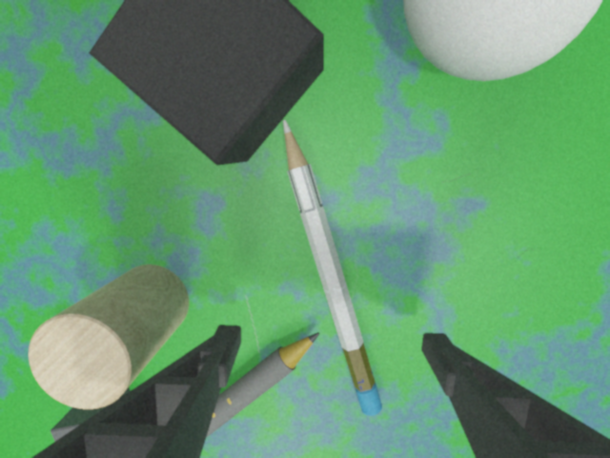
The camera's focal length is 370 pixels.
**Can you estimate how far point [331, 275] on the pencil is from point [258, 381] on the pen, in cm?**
5.2 cm

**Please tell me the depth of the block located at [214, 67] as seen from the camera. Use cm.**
9.1 cm

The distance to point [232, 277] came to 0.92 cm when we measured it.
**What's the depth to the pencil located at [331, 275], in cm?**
13.6 cm

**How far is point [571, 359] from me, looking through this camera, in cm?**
14.7 cm

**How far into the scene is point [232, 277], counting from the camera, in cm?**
That 0.92 cm doesn't fit this picture. I'd estimate 14.7 cm.

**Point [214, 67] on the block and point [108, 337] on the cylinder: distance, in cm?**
7.8 cm

